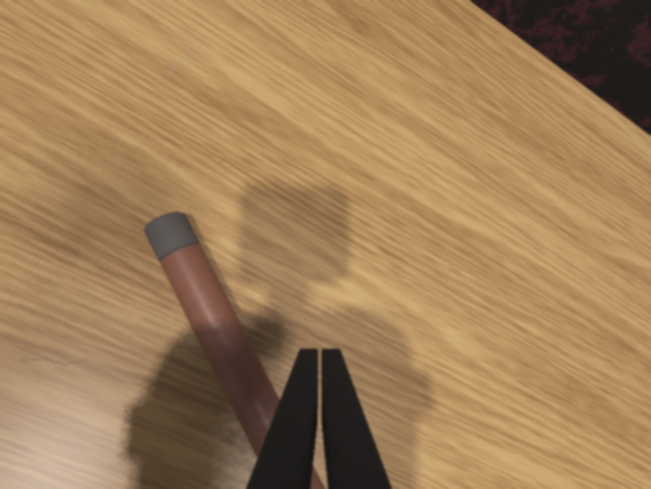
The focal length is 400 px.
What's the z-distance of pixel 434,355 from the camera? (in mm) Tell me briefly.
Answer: It's roughly 157 mm from the lens.
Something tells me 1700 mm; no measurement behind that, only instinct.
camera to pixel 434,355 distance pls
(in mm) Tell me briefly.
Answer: Close to 157 mm.
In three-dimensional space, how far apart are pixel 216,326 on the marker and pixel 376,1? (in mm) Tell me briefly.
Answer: They're about 172 mm apart.
